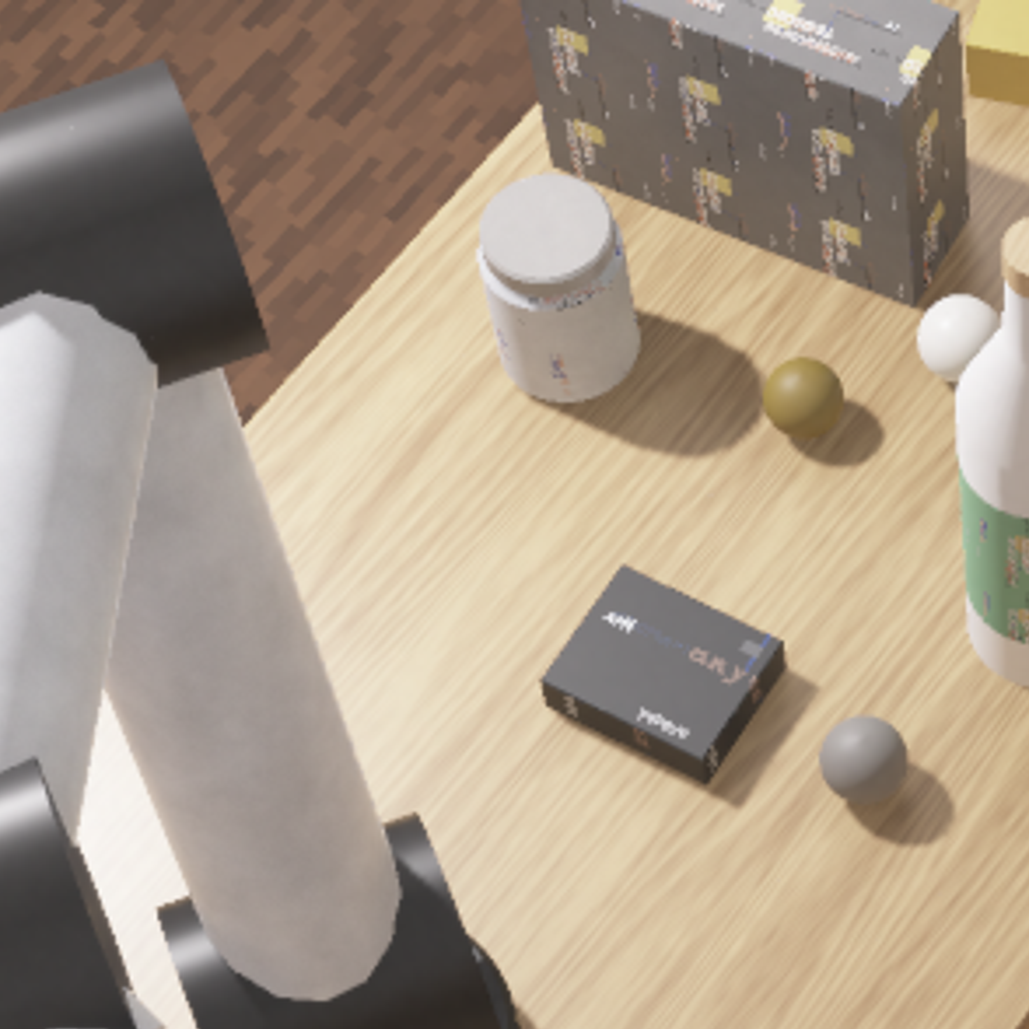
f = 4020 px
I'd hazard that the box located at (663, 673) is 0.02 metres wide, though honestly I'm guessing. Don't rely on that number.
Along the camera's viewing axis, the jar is 1.91 metres out.
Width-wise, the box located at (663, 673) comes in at 0.09 metres.
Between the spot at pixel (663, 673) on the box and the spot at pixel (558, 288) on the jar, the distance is 0.19 metres.
